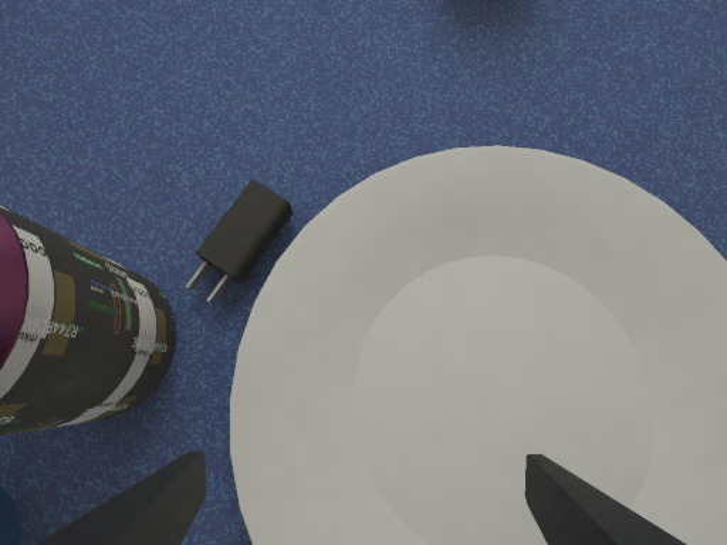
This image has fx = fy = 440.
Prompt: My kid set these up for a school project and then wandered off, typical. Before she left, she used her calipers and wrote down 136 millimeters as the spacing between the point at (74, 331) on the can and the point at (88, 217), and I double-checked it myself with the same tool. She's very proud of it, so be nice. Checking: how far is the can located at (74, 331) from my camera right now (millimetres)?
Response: 153 millimeters.

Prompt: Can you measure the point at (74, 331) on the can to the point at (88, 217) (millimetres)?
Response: 136 millimeters.

